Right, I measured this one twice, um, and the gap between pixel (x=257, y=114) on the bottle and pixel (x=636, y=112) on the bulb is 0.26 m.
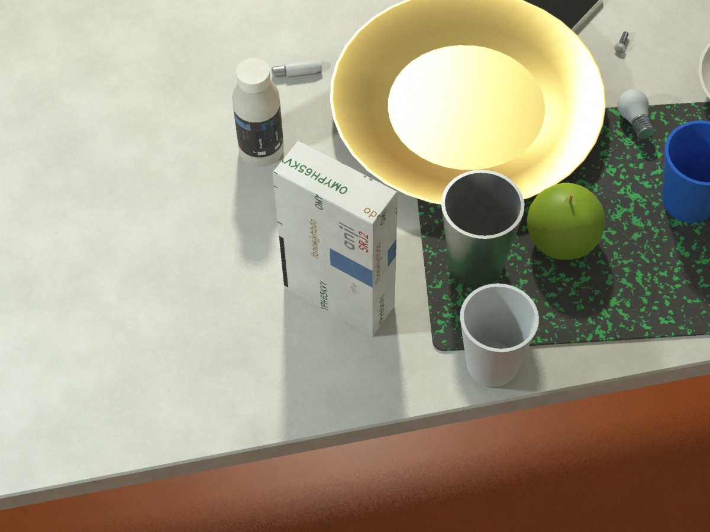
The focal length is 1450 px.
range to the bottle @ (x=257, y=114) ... 0.946 m.
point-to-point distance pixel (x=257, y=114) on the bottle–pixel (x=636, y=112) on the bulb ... 0.26 m.
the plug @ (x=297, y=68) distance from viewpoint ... 1.029 m.
